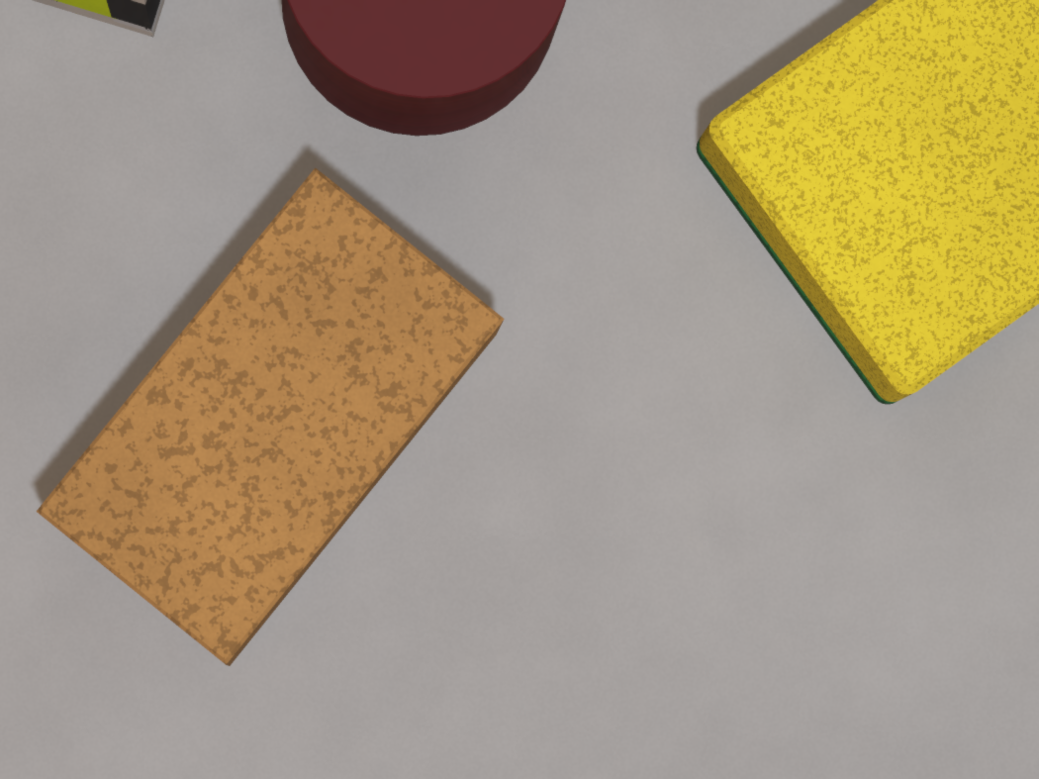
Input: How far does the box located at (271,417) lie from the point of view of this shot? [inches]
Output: 30.4
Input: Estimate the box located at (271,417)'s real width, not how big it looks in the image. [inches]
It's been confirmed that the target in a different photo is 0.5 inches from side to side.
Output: 2
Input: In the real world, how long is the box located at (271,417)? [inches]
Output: 3.6
